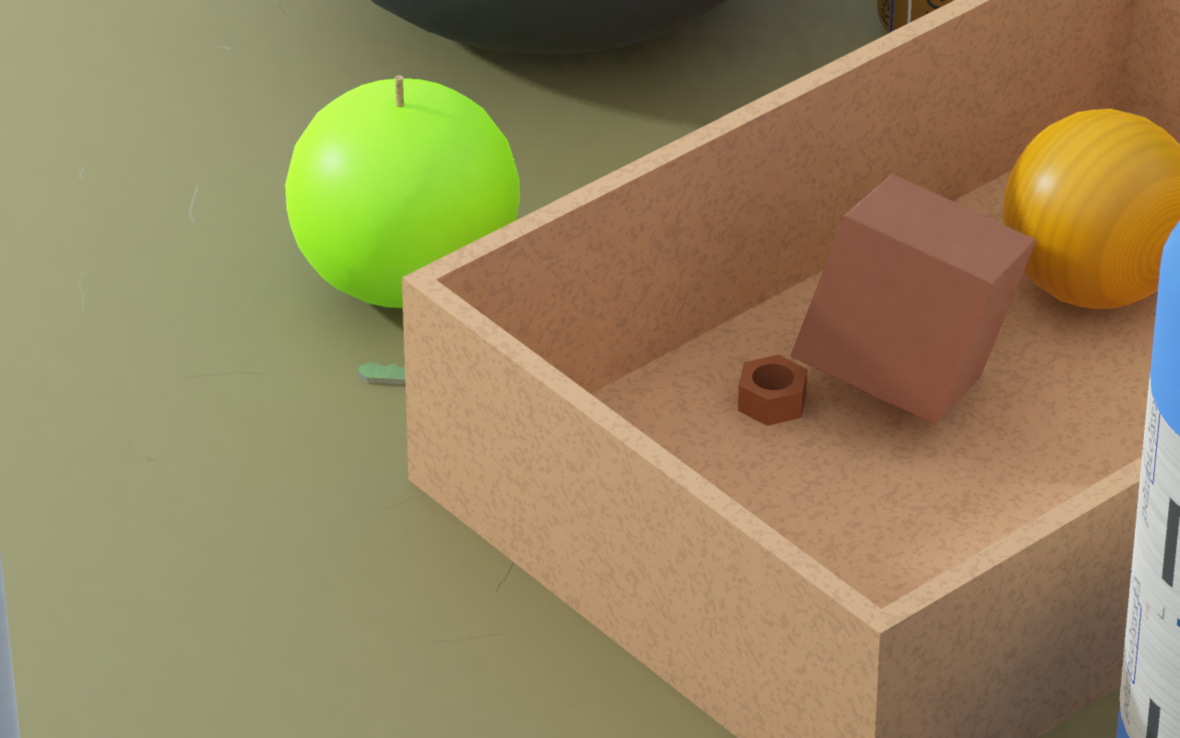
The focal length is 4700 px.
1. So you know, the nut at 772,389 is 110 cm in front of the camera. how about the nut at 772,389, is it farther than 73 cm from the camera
yes
